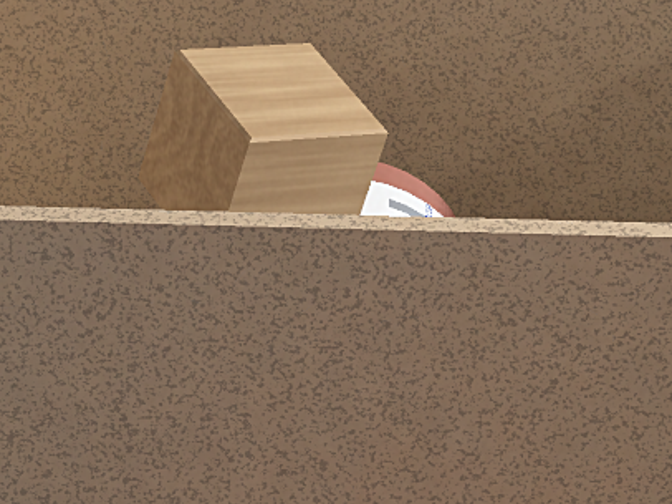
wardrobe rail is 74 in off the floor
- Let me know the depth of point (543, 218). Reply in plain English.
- Along the camera's viewing axis, point (543, 218) is 39.9 in out.
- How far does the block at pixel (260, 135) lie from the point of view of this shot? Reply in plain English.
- The distance from the camera to the block at pixel (260, 135) is 32.6 in.
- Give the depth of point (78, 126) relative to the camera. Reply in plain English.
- The range from the camera to point (78, 126) is 39.6 in.
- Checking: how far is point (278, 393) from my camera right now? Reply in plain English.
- The camera sees point (278, 393) at a depth of 29.6 in.
